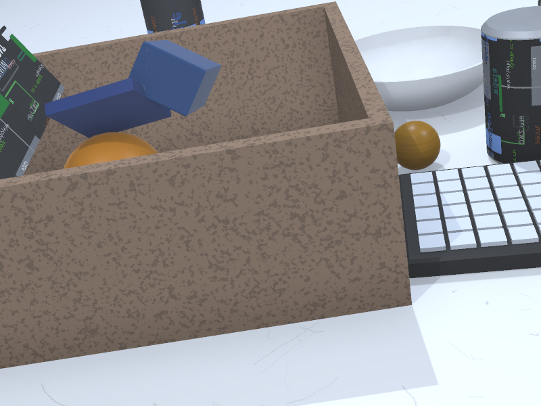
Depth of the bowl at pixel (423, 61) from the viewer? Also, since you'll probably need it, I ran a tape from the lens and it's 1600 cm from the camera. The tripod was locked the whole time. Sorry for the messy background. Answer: I think there's been a mix-up: it looks like 84.6 cm, not 1600 cm.
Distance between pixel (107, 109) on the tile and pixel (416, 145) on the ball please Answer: ~23.9 cm
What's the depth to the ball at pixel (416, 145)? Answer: ~62.7 cm
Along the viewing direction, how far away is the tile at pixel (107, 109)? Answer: ~56.8 cm
